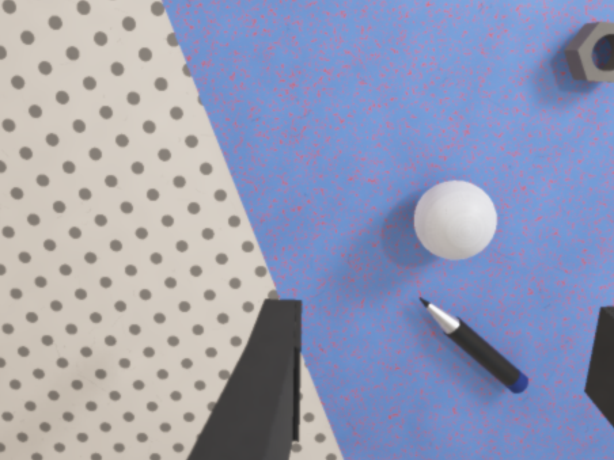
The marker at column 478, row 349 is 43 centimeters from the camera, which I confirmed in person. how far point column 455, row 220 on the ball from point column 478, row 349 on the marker Approx. 12.3 centimeters.
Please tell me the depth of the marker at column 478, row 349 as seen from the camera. 43 centimeters.
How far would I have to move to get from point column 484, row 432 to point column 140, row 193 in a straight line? Approx. 33.9 centimeters.
